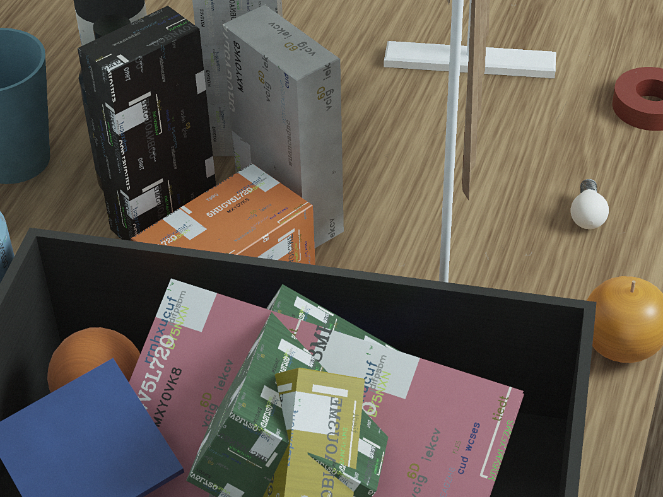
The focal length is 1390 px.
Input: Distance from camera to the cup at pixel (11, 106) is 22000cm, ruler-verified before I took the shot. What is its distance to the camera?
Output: That 22000cm doesn't fit this picture. I'd estimate 113.8cm.
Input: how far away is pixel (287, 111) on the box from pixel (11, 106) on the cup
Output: 24.8cm
